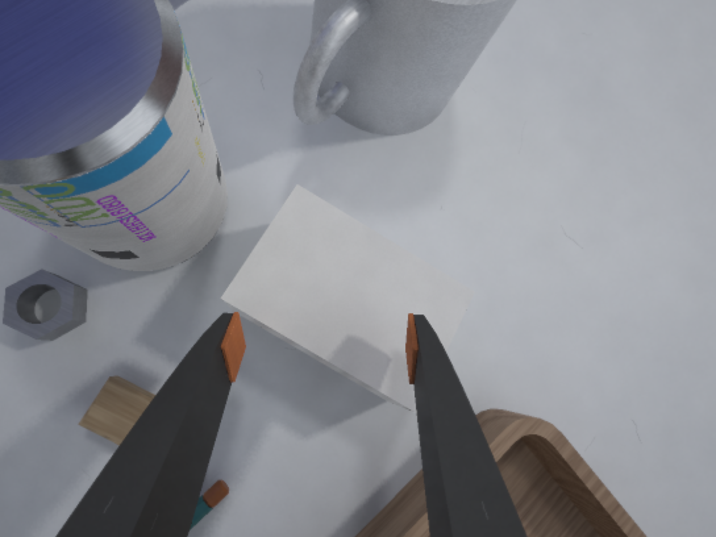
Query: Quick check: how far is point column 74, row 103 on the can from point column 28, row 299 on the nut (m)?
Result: 0.123
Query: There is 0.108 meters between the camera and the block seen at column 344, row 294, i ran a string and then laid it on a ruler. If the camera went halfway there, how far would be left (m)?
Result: 0.054
